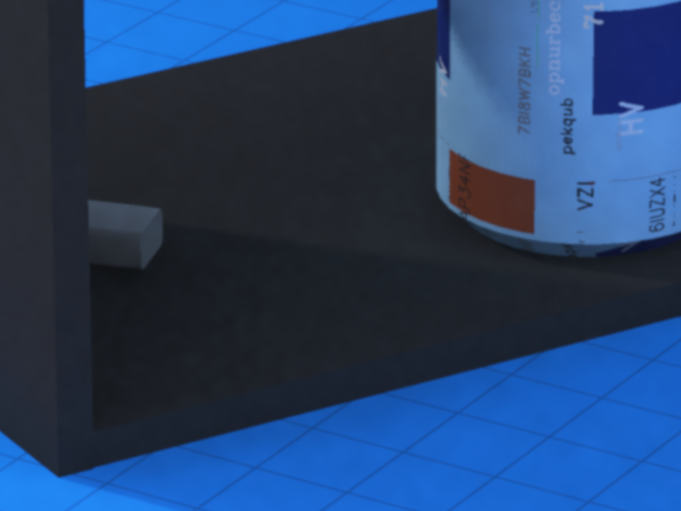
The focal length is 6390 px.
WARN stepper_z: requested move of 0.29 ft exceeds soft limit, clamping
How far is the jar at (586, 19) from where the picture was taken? Estimated at 5 ft.
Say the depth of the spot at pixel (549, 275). 5 ft from the camera.
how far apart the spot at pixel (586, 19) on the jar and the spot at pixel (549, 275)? Just about 0.2 ft.
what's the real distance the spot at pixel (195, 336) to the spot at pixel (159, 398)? approx 0.1 ft
